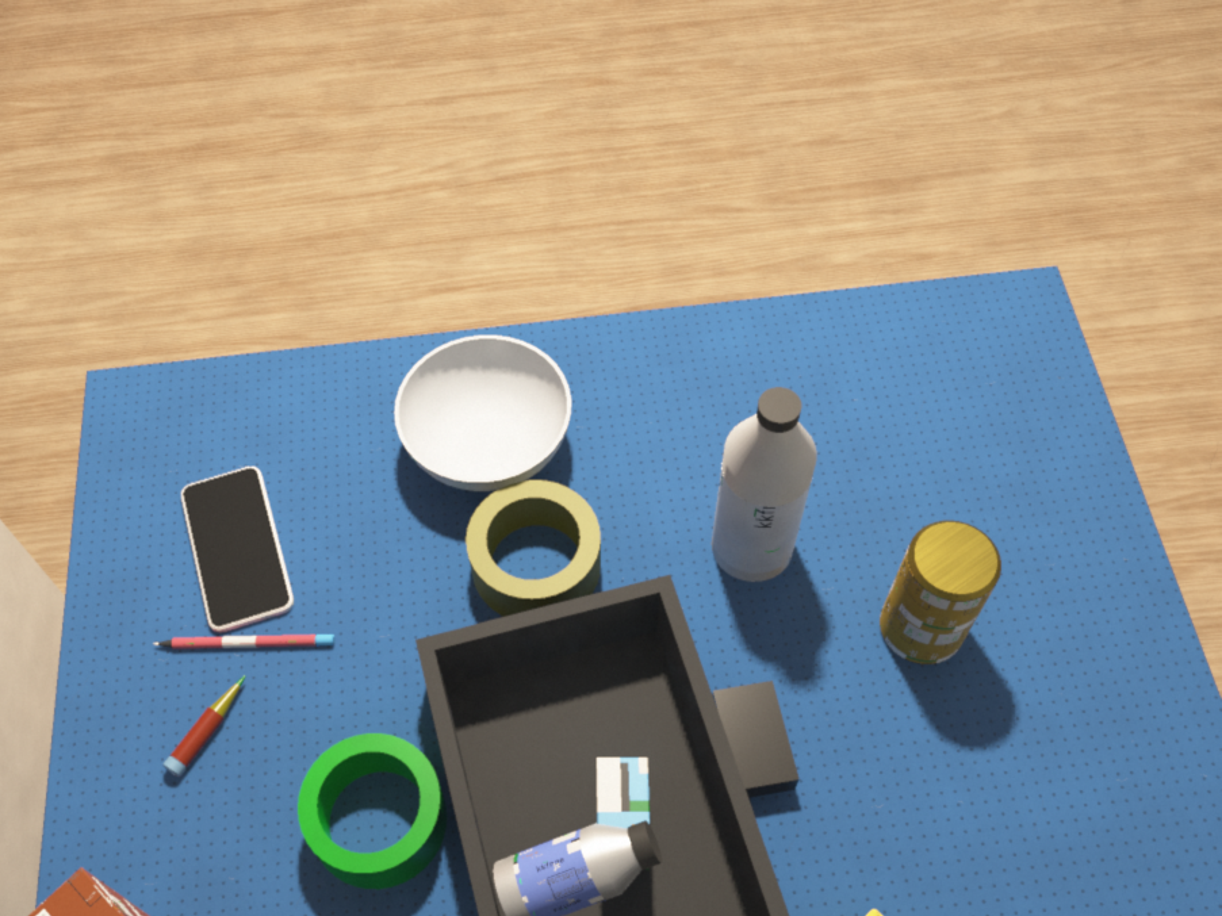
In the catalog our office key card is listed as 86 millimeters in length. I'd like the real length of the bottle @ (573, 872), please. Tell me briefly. The overall length of the bottle @ (573, 872) works out to 111 millimeters.
